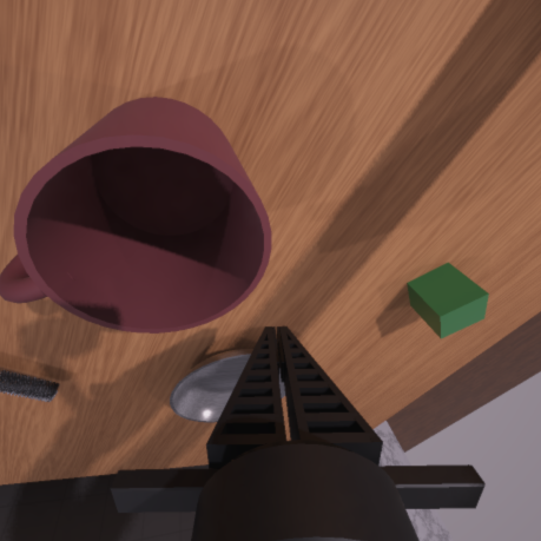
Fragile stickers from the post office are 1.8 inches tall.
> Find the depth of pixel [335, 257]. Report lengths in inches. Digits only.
9.1
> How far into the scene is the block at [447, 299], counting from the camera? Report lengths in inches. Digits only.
10.2
